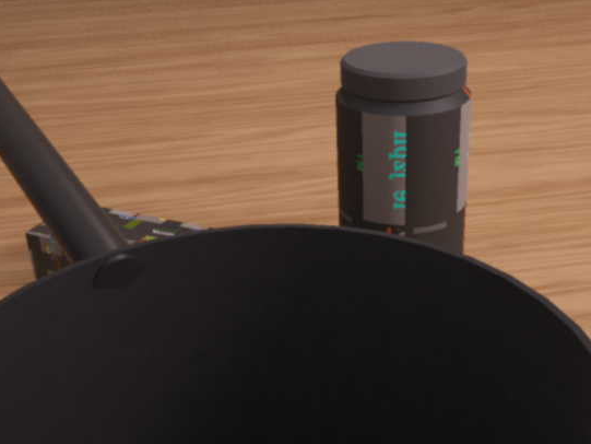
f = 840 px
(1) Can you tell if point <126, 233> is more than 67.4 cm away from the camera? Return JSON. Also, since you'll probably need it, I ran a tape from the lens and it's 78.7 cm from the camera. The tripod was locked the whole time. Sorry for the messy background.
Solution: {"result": true}
